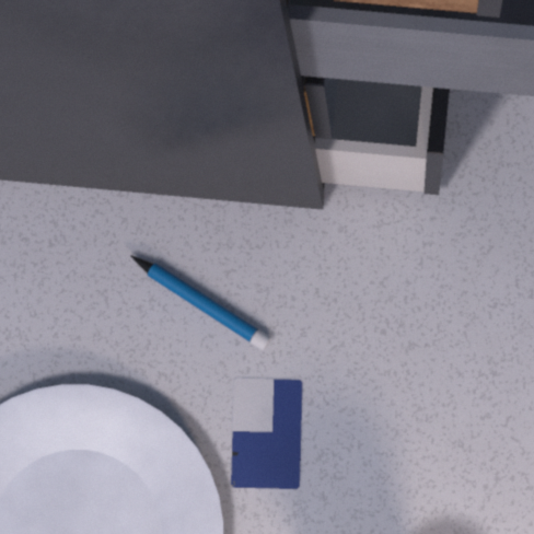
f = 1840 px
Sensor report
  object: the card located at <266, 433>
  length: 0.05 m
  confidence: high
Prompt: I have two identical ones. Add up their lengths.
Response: 0.1 m

